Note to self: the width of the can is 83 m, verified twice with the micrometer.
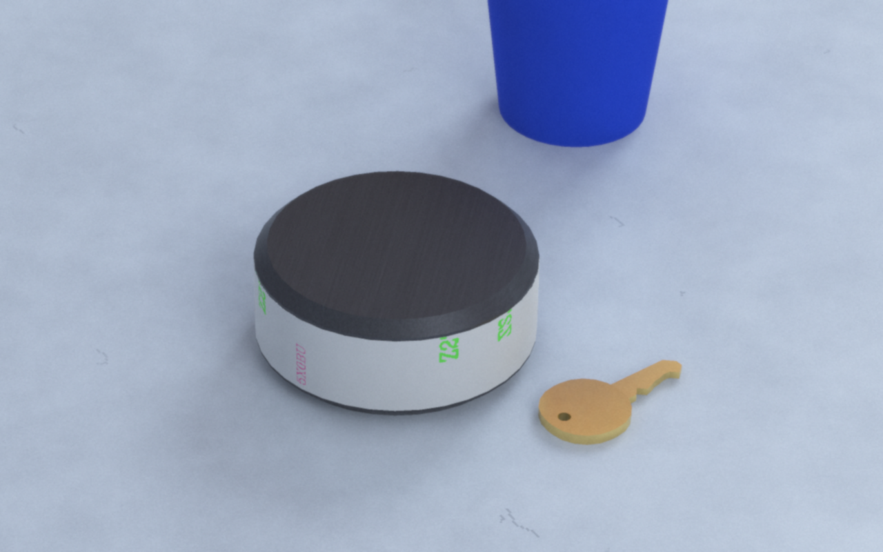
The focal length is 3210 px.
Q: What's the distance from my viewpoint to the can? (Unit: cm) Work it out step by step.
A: 83 m can't be right, so I'll go by the picture.
Real span: about 8.3 cm
Opposite edges: (254, 293), (537, 293)
Span in the image = 537 - 254 = 283 px
Depth = focal length * real span / span in the image = 3210 * 8.3 / 283 = 94.1 cm
